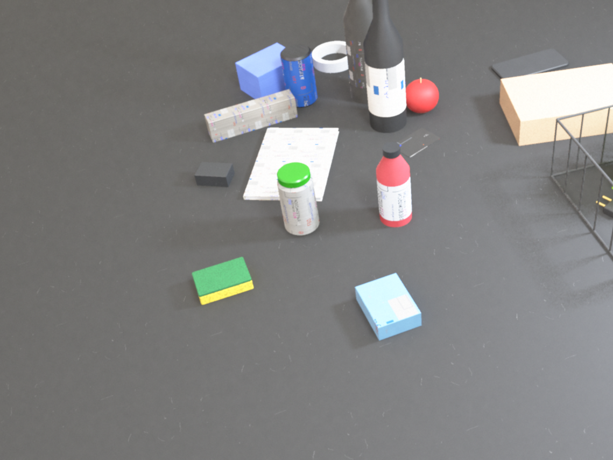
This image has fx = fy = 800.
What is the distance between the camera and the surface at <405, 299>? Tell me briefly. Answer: Roughly 1.256 m from the viewpoint.
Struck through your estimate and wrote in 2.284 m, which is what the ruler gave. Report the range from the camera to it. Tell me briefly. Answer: 2.284 m.
